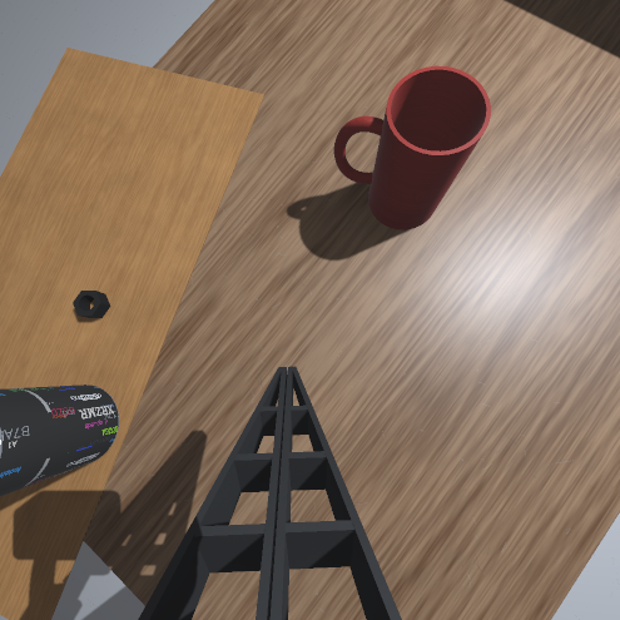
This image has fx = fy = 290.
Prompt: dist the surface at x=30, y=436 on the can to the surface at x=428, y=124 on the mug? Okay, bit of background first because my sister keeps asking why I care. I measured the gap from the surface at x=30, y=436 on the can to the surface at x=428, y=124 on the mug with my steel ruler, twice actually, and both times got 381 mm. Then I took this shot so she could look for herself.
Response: 381 mm

